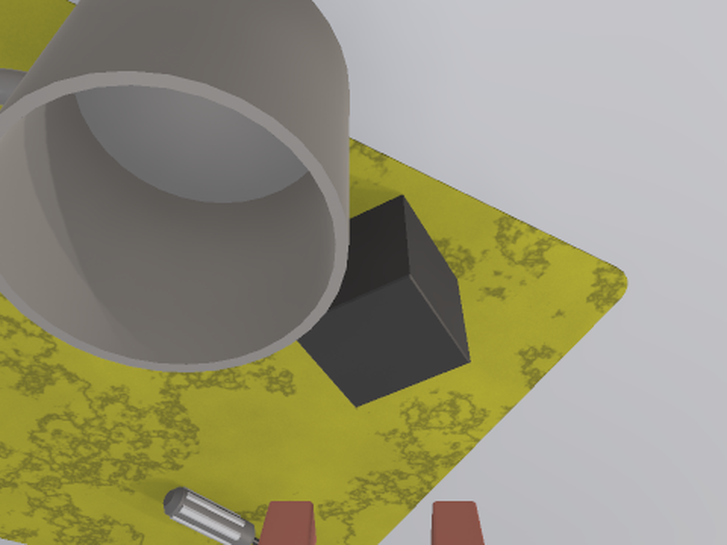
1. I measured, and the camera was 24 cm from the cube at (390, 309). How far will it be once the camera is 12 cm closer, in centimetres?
12 cm.
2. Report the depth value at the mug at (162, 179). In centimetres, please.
26 cm.
